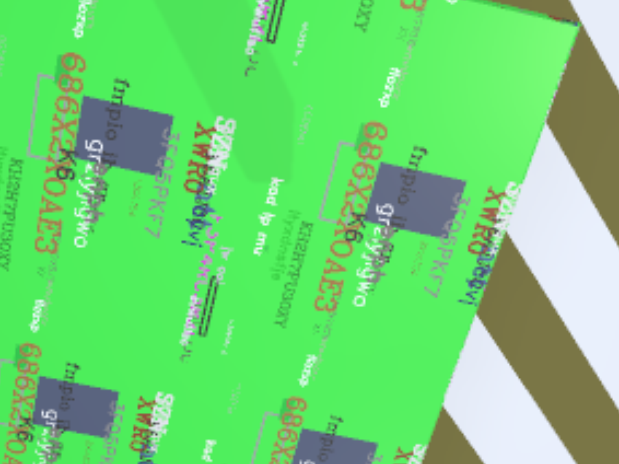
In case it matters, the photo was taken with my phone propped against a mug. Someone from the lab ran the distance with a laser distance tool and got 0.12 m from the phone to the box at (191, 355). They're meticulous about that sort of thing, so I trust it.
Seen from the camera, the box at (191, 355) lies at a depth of 0.12 m.
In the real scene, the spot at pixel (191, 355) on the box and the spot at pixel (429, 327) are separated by 0.045 m, point to point.
